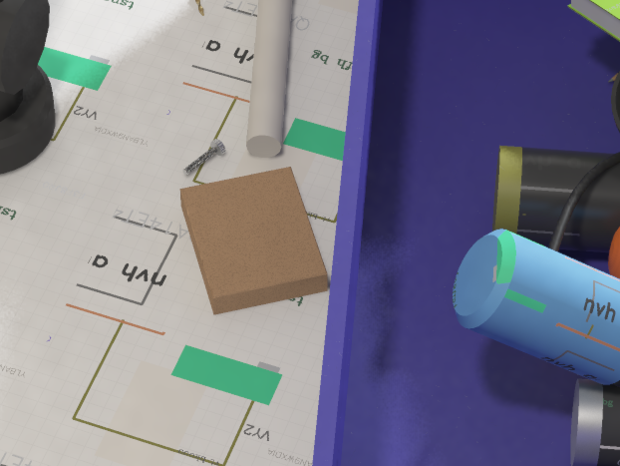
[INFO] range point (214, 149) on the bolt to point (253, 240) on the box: 0.1 meters.
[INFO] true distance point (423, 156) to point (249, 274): 0.17 meters.
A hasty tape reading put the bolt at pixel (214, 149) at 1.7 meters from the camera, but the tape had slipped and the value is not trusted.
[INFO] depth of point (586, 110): 1.7 meters.
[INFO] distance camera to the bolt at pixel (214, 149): 1.67 meters.
